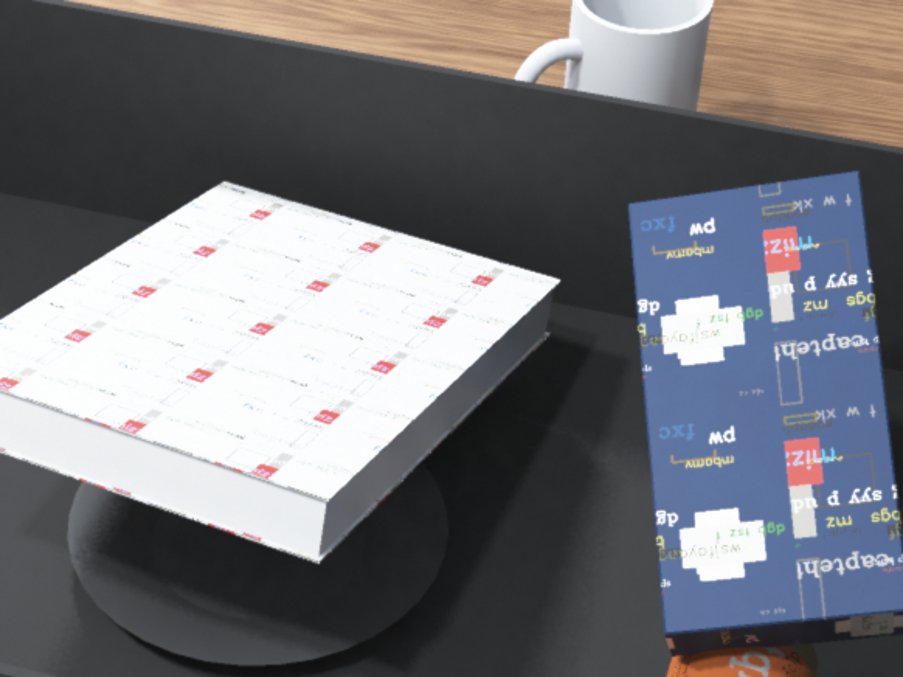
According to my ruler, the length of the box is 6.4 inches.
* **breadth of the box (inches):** 3.1
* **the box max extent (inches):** 6.4
